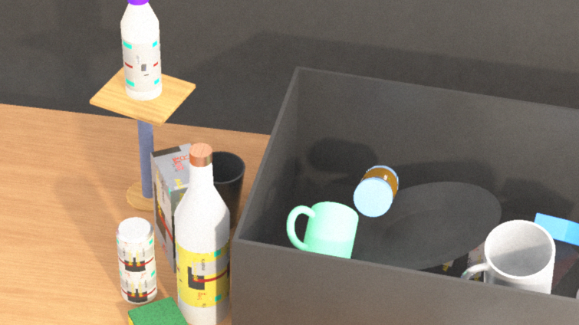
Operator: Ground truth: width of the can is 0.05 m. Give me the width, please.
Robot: 0.05 m
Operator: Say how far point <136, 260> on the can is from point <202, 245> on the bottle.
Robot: 0.12 m
